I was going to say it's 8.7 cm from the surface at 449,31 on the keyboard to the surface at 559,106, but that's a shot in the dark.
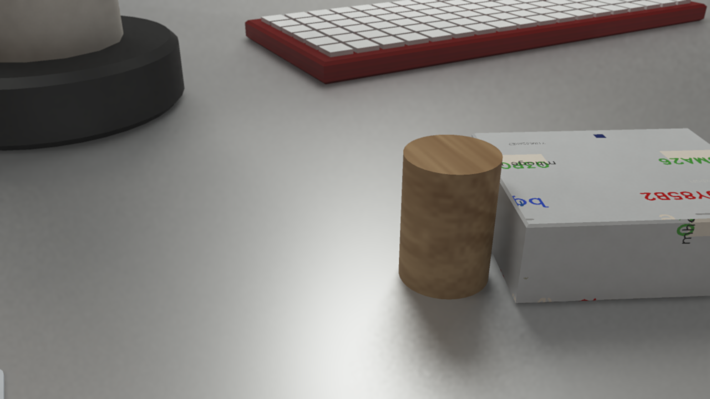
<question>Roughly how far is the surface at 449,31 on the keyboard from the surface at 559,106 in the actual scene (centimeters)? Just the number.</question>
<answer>11.4</answer>
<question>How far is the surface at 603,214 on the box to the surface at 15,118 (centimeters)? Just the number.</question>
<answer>25.4</answer>
